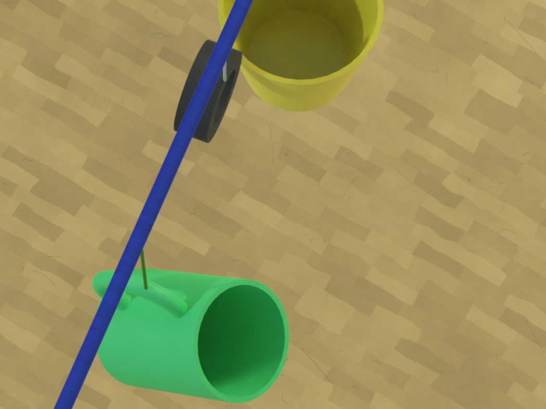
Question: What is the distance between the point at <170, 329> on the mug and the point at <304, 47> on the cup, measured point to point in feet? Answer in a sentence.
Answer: The straight-line distance between the point at <170, 329> on the mug and the point at <304, 47> on the cup is 0.7 feet.

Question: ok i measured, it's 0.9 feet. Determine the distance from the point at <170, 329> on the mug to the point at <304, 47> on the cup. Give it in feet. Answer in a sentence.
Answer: The 3D distance between the point at <170, 329> on the mug and the point at <304, 47> on the cup comes to 0.9 feet.

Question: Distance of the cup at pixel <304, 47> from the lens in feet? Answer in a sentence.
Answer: Measured from the camera, the cup at pixel <304, 47> is 7.1 feet away.

